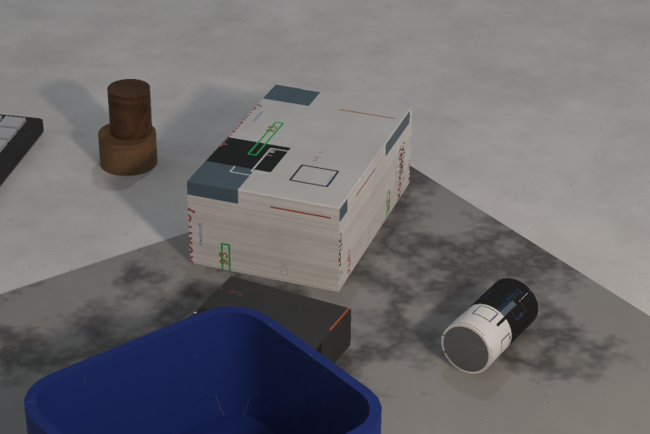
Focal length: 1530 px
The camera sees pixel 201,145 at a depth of 1151 millimeters.
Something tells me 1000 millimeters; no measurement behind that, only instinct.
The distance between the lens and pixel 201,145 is 1151 millimeters.
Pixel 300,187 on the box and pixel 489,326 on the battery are 158 millimeters apart.
